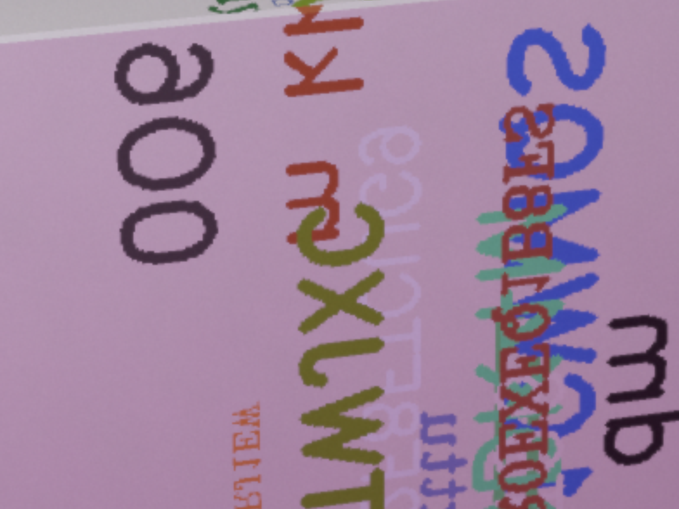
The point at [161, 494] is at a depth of 56.1 cm.
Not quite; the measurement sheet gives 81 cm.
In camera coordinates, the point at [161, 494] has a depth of 81 cm.
